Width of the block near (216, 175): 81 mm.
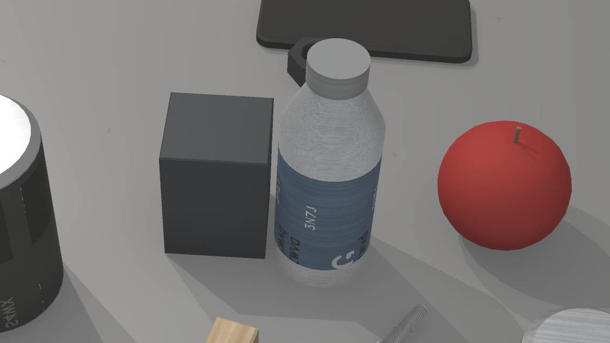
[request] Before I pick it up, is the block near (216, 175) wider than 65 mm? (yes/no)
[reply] Yes.
